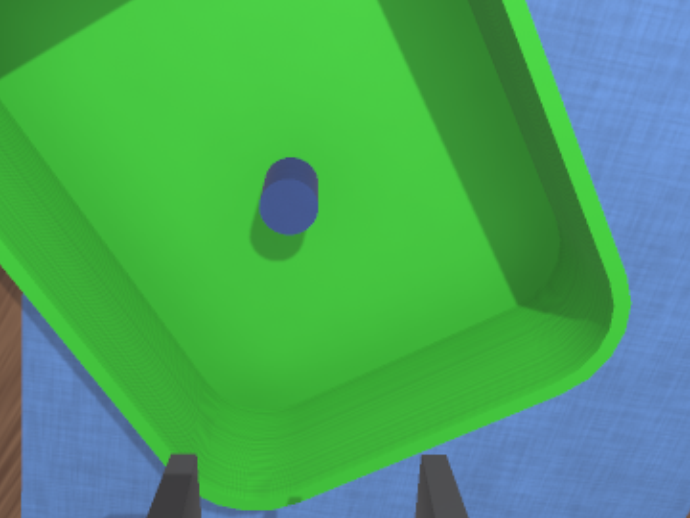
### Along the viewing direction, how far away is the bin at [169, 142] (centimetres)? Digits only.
29.5

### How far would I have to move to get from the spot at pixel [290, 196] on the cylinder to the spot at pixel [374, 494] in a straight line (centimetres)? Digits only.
19.8

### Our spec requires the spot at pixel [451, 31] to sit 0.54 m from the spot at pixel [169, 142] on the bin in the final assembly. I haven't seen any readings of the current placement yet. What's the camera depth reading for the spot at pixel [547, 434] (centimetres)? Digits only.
37.2

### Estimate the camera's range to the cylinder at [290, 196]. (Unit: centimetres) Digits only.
27.5

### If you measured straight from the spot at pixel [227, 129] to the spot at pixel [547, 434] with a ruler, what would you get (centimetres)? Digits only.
23.4

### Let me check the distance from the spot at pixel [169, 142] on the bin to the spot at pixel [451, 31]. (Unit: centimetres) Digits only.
12.7

